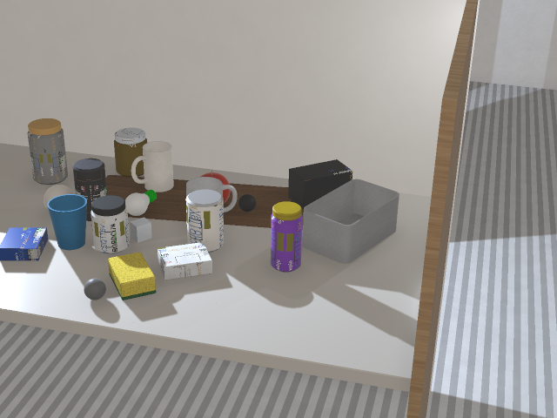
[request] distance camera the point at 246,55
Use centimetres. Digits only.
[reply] 220
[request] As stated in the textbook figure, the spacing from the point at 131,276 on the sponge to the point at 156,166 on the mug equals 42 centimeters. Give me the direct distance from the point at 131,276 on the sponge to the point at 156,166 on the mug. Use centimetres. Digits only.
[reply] 42
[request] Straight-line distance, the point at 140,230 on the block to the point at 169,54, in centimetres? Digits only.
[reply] 69
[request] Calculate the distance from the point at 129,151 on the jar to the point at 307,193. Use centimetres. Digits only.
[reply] 44
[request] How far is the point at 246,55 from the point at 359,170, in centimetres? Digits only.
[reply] 42
